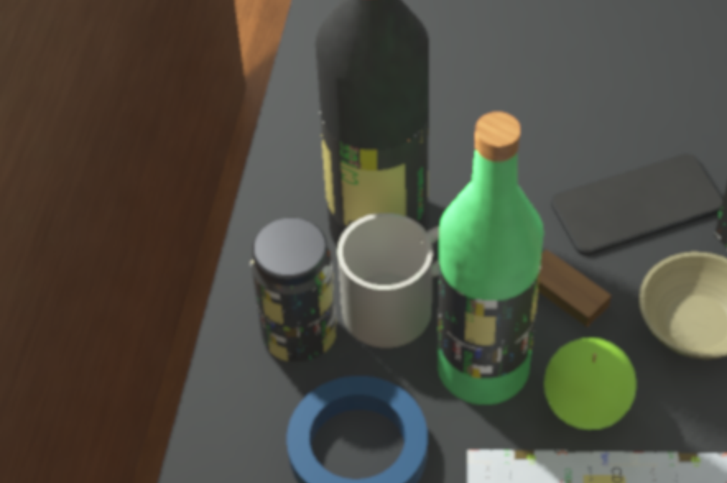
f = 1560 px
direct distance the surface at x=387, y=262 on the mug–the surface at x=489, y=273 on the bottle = 22.1 cm
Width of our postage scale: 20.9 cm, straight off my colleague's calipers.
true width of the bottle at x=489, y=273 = 7.3 cm
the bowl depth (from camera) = 133.2 cm
